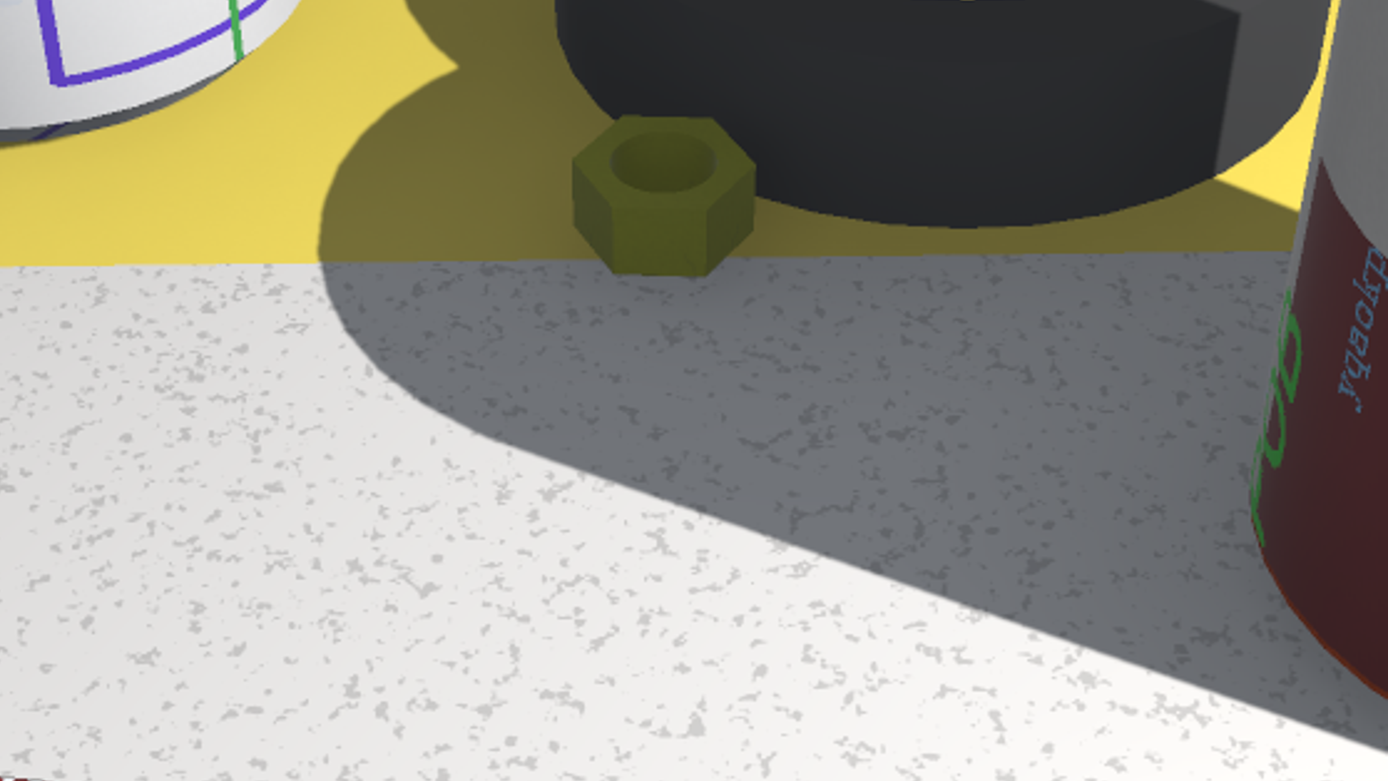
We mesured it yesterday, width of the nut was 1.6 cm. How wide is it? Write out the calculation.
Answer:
Actual span: about 1.6 cm (given)
Answer: 1.6 cm
